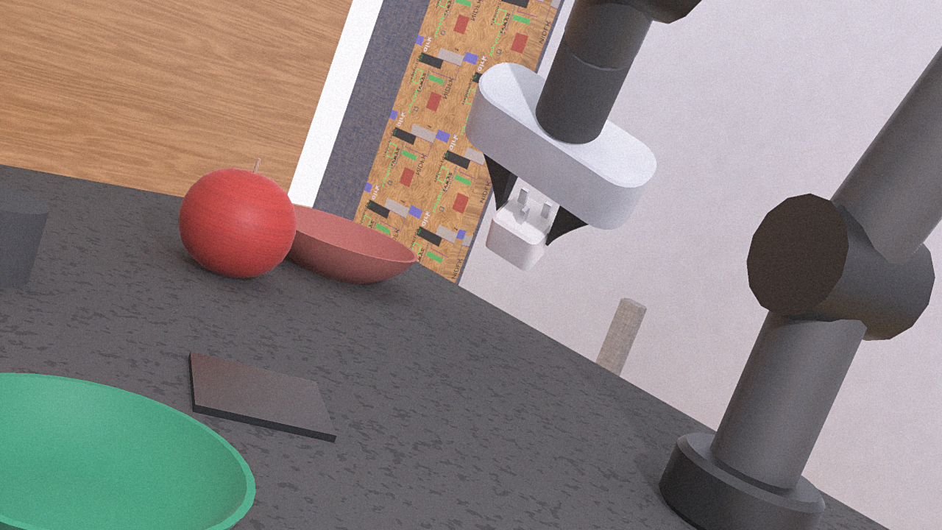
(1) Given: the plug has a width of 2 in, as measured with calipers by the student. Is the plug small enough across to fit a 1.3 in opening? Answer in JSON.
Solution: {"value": false}
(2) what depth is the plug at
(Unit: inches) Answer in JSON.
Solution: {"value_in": 30.8}
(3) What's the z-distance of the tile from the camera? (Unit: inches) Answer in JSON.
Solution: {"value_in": 18.8}
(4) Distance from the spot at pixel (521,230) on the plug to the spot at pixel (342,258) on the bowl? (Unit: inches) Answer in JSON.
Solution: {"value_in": 5.6}
